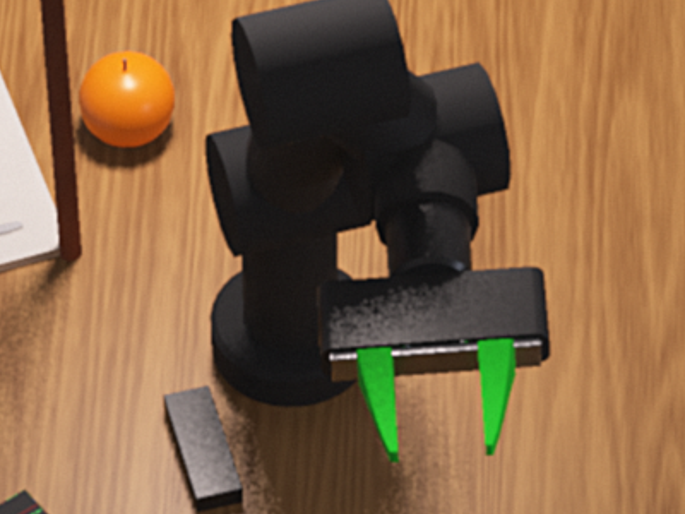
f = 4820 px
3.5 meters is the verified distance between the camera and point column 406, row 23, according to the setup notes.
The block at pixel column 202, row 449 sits 3.2 meters from the camera.
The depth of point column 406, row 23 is 3.5 meters.
